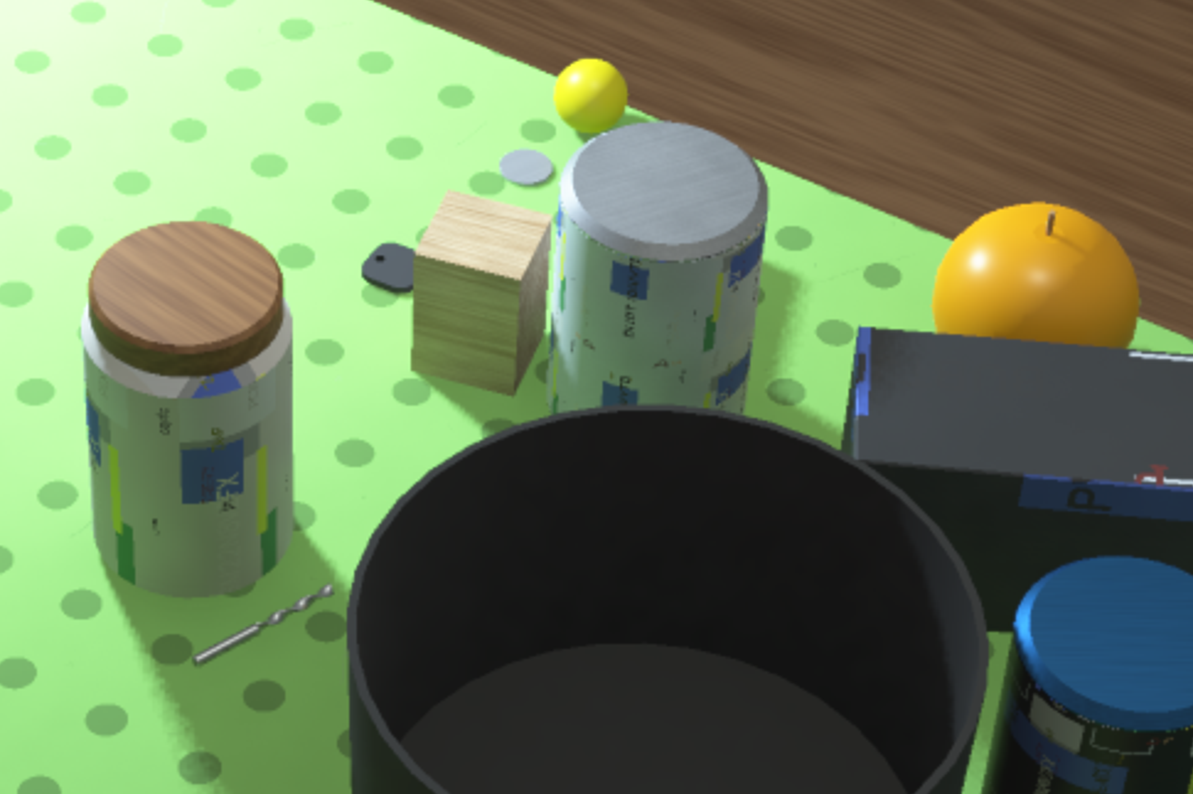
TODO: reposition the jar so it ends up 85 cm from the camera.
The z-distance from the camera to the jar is 126 cm.
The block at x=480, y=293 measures 5 cm across.
